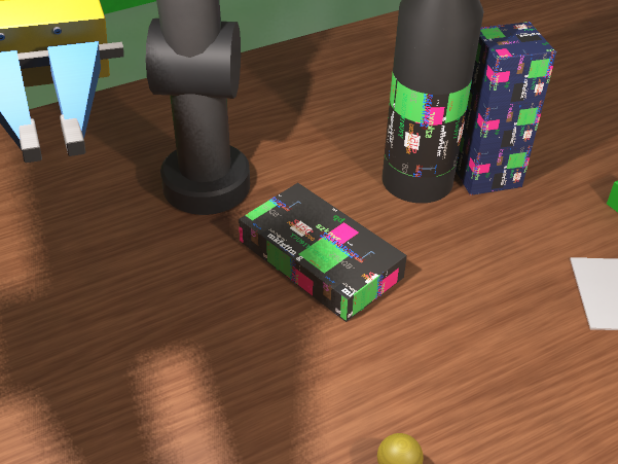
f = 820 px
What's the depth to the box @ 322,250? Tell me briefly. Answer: About 871 millimetres.
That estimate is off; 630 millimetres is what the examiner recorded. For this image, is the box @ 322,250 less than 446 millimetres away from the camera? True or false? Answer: False
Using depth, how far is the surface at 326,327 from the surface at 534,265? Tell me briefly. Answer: Straight line: 181 millimetres.
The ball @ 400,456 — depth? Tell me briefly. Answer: The camera is 499 millimetres from the ball @ 400,456.
